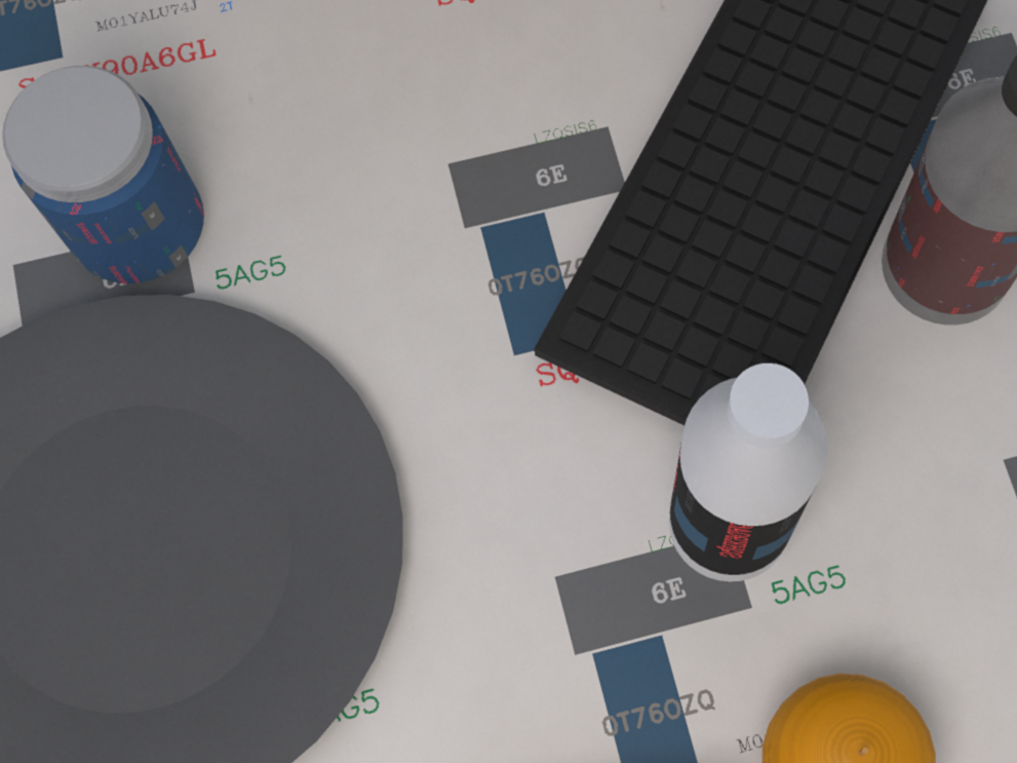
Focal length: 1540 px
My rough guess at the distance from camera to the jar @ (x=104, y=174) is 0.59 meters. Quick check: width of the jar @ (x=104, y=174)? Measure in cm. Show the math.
Depth ≈ 72.7 cm
Endpoints: (46, 219), (163, 128)
Apparent size = √((163 − 46)² + (219 − 128)²) = 148 px
Actual size = depth × apparent size ÷ focal length = 72.7 × 148 ÷ 1540 = 7.0 cm
